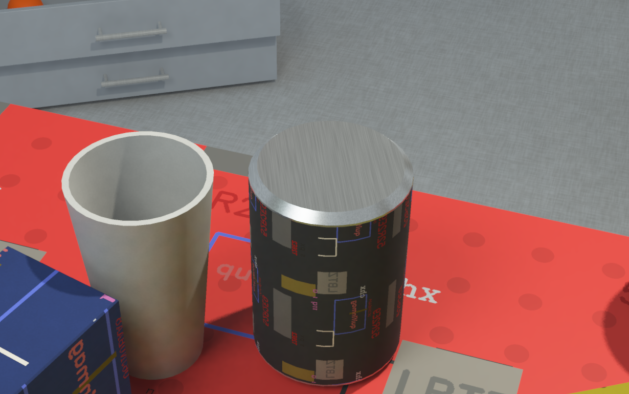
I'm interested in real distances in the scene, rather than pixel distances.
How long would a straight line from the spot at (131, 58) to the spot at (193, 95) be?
Approximately 0.154 meters.
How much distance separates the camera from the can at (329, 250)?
Approximately 0.497 meters.
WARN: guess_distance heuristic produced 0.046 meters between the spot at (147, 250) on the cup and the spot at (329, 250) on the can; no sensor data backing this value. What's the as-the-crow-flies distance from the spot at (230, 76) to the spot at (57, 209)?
Approximately 1.698 meters.
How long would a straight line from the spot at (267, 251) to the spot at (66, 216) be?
Approximately 0.183 meters.
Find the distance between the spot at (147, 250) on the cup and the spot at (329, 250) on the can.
Approximately 0.078 meters.
